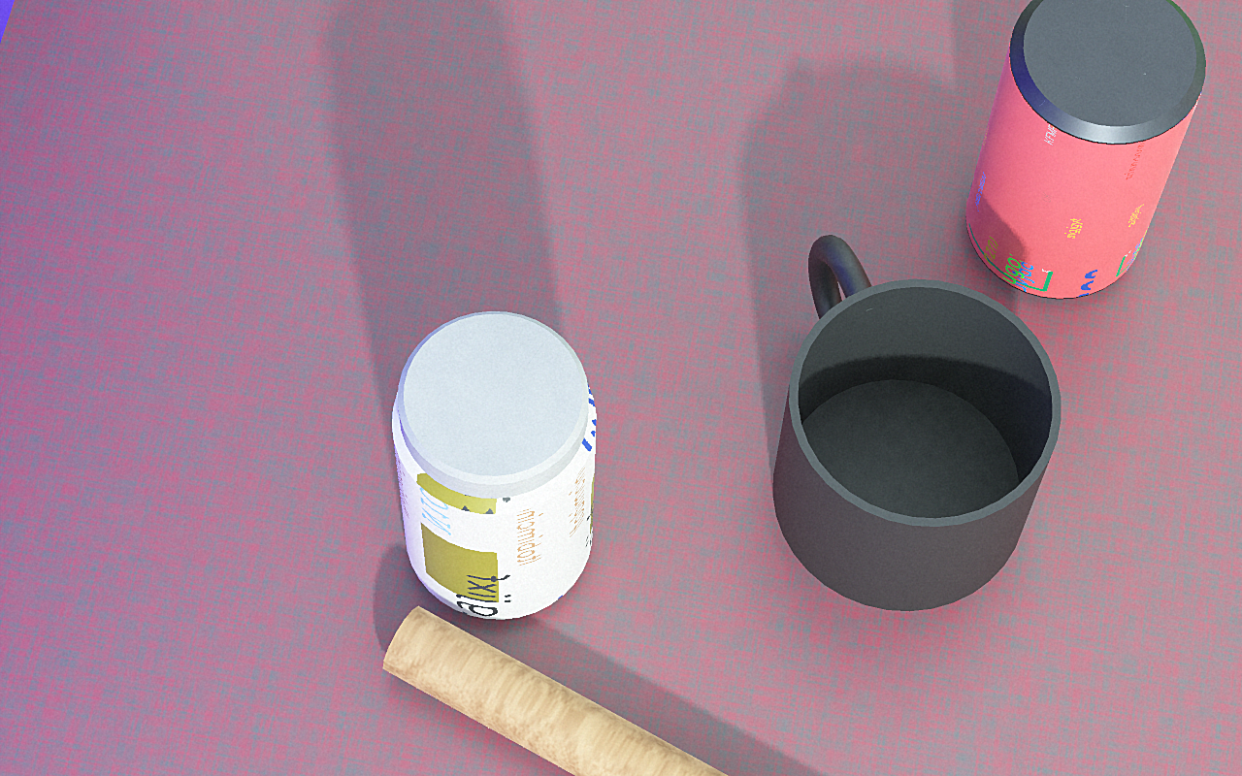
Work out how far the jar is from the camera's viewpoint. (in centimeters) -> approx. 90 cm
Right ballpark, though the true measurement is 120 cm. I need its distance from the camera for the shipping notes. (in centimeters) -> 120 cm
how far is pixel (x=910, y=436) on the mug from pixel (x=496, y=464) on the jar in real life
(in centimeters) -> approx. 26 cm
